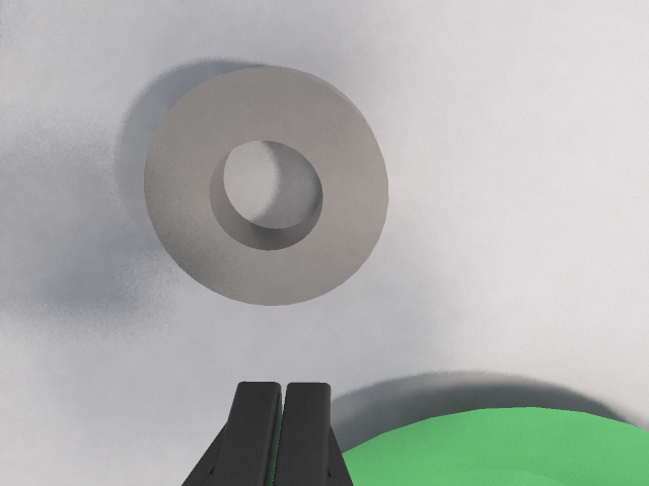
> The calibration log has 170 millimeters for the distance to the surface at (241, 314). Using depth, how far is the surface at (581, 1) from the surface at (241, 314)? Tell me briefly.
The Euclidean distance from the surface at (581, 1) to the surface at (241, 314) measures 138 millimeters.
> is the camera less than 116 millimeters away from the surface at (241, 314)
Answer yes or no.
No
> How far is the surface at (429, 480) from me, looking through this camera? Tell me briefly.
The depth of the surface at (429, 480) is 190 millimeters.
